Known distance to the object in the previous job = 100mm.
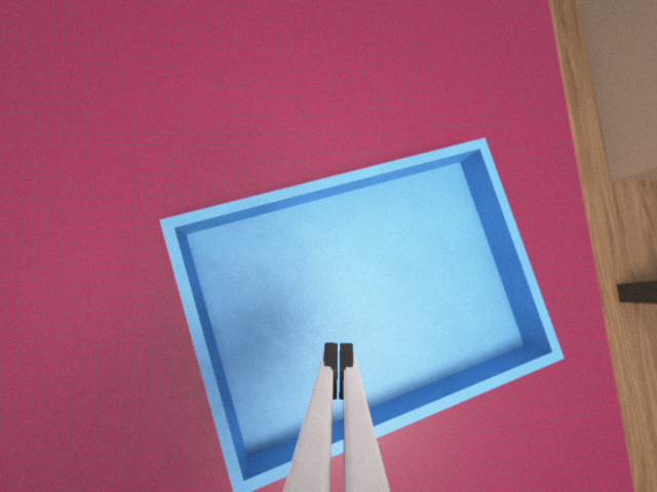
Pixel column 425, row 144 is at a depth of 303mm.
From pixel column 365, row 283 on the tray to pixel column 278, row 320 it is 79mm.
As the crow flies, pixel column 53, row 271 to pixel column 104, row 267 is 34mm.
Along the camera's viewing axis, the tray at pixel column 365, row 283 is 274mm out.
